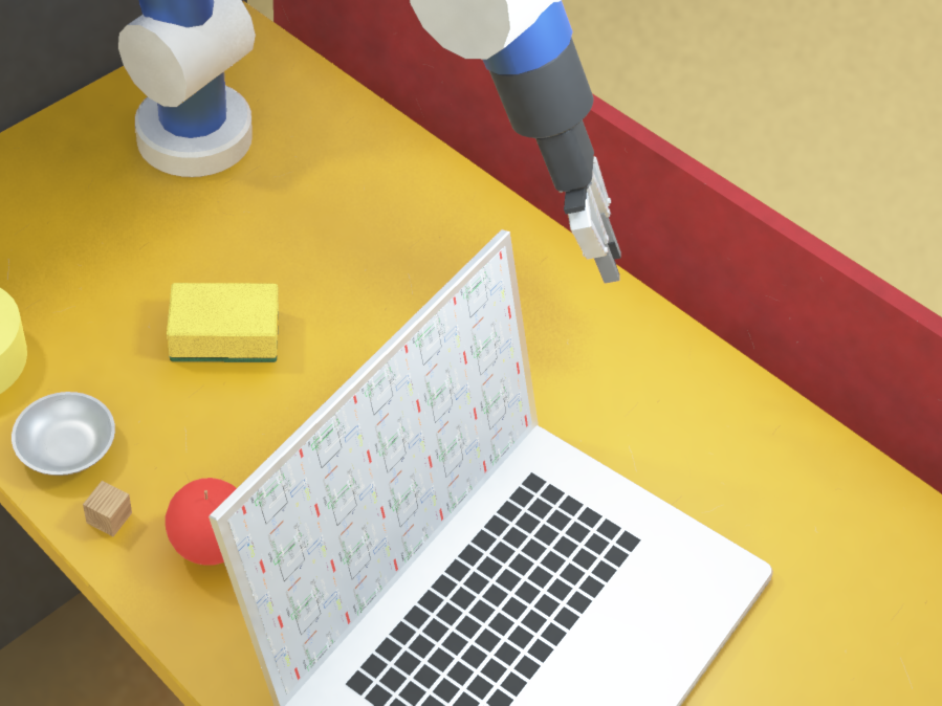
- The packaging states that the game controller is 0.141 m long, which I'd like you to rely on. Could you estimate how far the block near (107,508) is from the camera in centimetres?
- 133 centimeters
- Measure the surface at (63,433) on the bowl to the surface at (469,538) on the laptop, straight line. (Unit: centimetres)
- 38 centimeters
